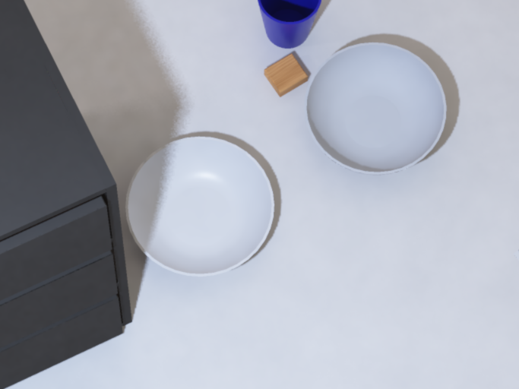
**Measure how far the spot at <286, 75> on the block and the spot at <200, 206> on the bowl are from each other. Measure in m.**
0.19

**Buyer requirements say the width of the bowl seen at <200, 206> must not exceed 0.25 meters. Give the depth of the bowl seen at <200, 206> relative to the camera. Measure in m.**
2.95

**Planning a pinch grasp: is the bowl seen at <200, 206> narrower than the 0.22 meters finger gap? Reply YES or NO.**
YES

